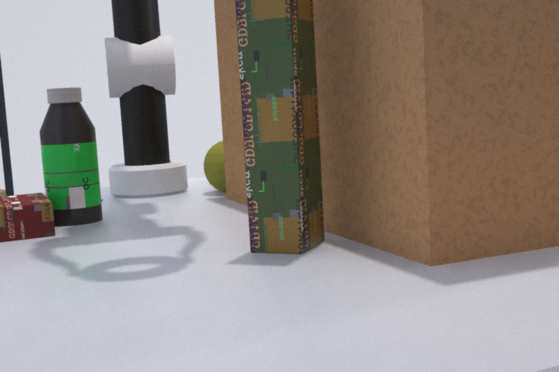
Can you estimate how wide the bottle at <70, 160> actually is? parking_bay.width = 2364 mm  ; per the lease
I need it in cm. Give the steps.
Distance from the camera ~ 66.8 cm
Opposite edges: (42, 158), (96, 154)
Size in pixels = sqrt((96 - 42)**2 + (158 - 154)**2) = 54 px
Focal length ~ 750 px
Real size = distance from the camera * size in pixels / focal length = 66.8 * 54 / 750 = 4.8 cm
